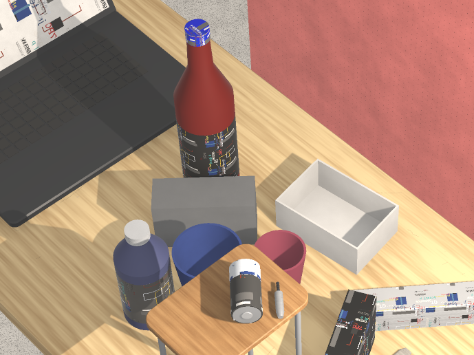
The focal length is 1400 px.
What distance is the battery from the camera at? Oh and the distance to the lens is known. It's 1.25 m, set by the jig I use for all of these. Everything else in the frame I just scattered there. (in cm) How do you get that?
Distance from the camera ≈ 125.0 cm (from the question)
There's nothing to calculate: the depth is 125.0 cm.
